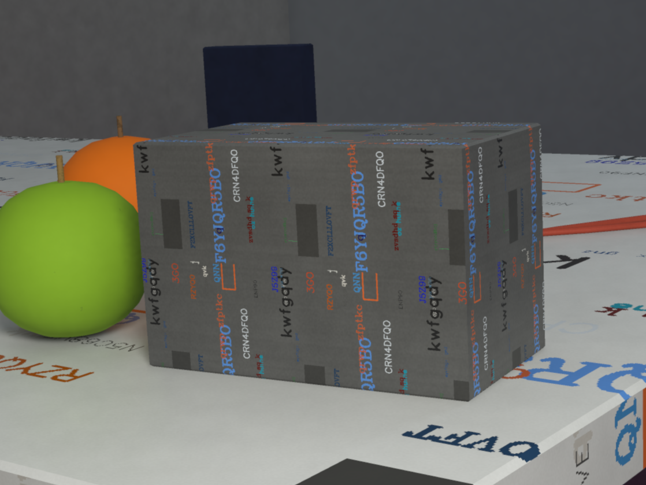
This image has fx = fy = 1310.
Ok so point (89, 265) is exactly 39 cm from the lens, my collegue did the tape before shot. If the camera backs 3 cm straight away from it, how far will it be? 42 cm.
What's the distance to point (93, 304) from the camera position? 39 cm.
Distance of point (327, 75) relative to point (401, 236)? 405 cm.
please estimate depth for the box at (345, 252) 34 cm.
